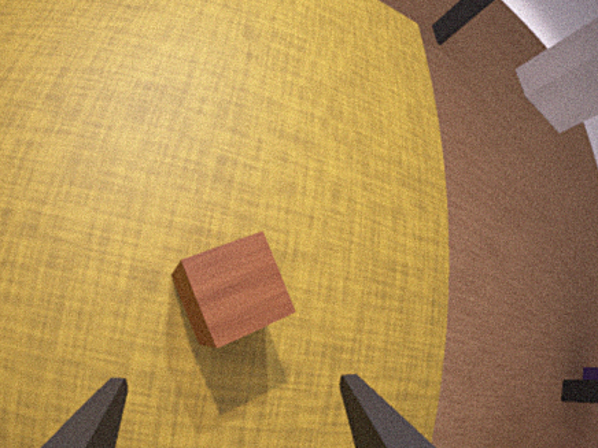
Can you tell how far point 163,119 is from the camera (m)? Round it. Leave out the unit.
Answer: 0.22
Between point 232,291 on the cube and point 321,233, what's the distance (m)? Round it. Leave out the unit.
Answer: 0.1
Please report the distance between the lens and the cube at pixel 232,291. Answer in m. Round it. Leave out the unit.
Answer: 0.16
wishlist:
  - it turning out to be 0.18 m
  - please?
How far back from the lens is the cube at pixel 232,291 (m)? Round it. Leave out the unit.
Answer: 0.16
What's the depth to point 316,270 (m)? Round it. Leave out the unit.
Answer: 0.24
